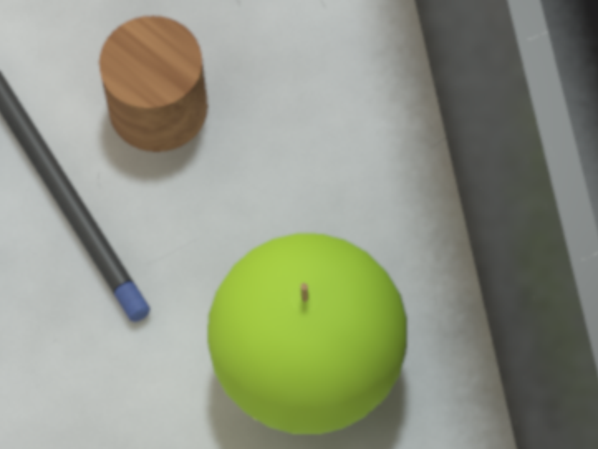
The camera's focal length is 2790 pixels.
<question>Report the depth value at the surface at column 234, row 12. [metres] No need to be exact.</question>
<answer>1.01 m</answer>
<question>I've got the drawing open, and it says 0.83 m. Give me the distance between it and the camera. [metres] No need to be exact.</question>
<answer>0.83 m</answer>
